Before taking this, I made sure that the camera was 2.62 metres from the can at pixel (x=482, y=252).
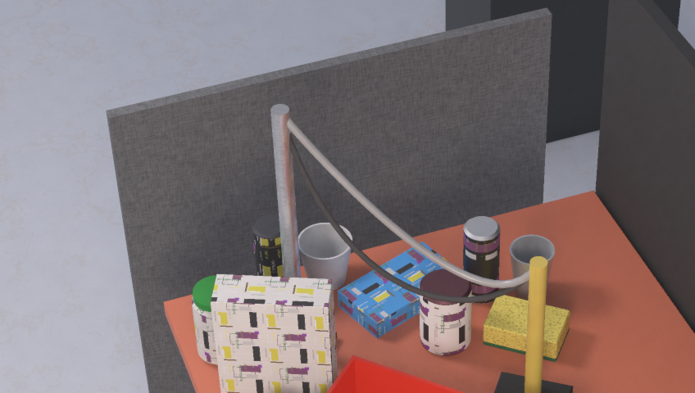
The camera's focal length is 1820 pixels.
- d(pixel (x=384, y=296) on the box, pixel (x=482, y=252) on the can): 0.16 metres.
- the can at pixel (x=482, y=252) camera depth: 2.62 metres.
